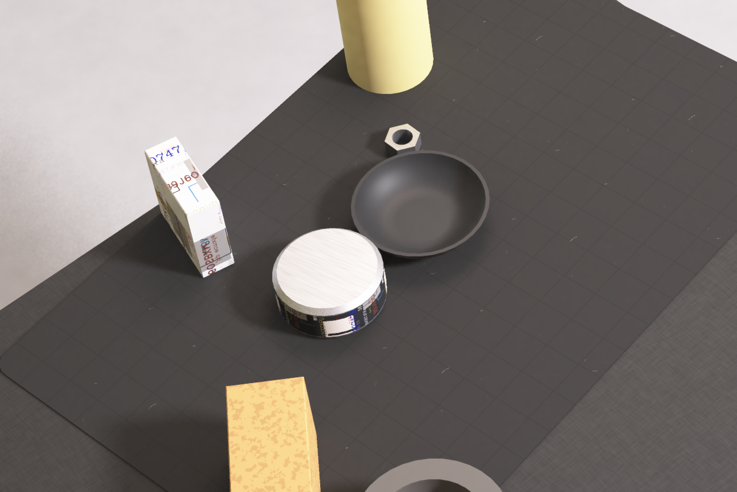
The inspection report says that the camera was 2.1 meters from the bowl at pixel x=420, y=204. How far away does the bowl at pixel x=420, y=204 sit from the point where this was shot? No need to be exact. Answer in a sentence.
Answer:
Seen from the camera, the bowl at pixel x=420, y=204 lies at a depth of 2.1 meters.
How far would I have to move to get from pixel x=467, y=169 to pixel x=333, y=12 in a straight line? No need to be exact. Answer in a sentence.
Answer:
The vector from pixel x=467, y=169 to pixel x=333, y=12 has a length of 1.5 meters.
